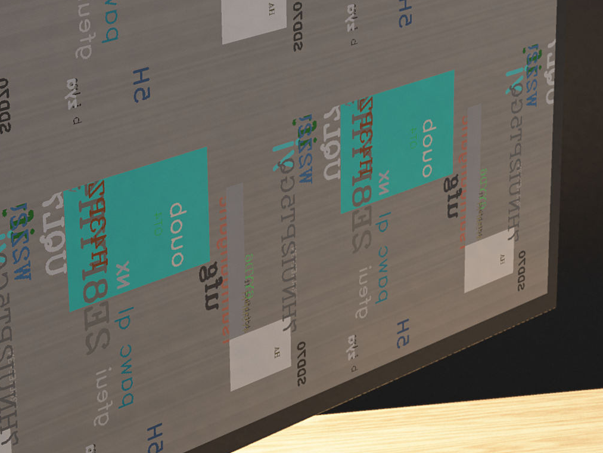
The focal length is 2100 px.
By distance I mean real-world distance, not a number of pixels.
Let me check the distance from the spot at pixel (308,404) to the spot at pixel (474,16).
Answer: 21 cm
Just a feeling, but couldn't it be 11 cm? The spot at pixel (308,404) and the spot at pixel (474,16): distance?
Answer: 21 cm
